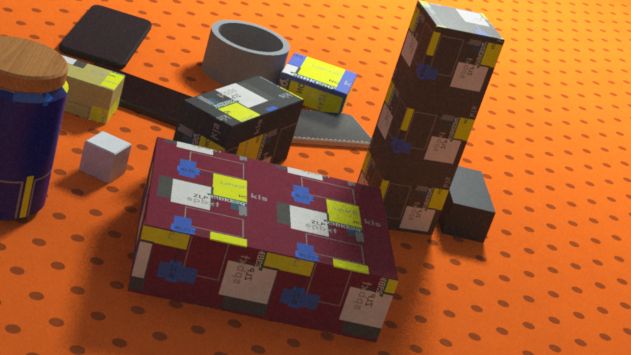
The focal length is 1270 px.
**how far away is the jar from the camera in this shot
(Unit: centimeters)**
99.8 centimetres

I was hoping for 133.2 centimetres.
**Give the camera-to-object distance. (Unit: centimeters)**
99.8 centimetres

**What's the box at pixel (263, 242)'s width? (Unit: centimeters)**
21.1 centimetres

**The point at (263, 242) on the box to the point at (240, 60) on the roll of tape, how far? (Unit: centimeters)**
43.9 centimetres

